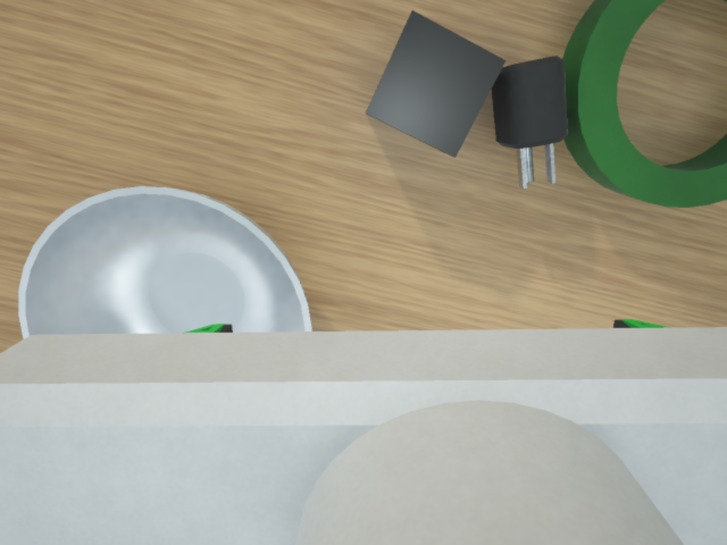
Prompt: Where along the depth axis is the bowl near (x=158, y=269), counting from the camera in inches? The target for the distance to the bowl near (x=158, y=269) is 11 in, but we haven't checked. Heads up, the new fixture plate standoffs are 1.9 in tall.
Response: 9.8 in

